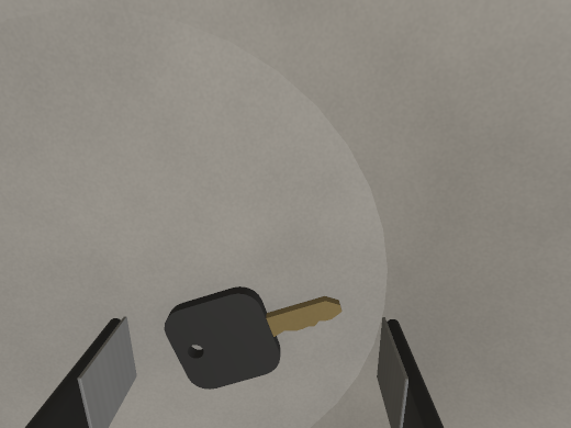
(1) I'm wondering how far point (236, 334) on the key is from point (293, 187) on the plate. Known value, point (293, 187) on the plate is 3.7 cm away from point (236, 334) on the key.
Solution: 3.7 cm.
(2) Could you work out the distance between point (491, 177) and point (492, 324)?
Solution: Roughly 3.3 cm.
